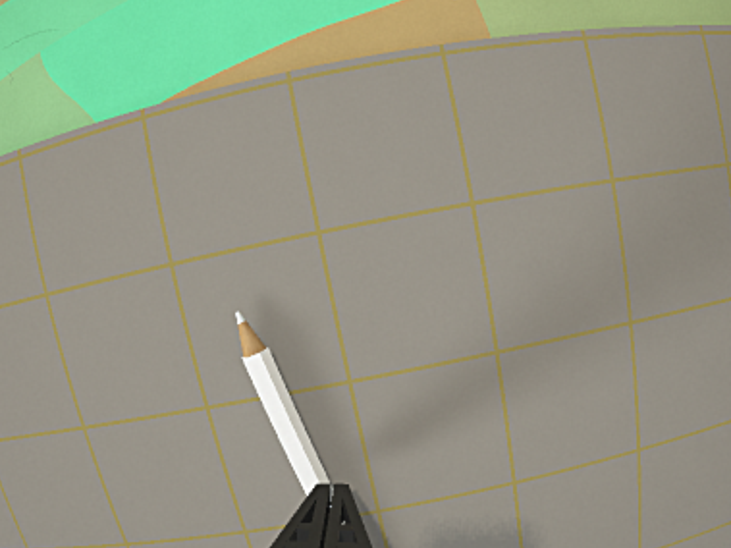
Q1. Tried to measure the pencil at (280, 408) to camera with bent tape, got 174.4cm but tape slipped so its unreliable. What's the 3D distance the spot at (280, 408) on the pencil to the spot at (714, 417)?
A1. roughly 12.7cm

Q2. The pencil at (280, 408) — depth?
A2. roughly 14.1cm

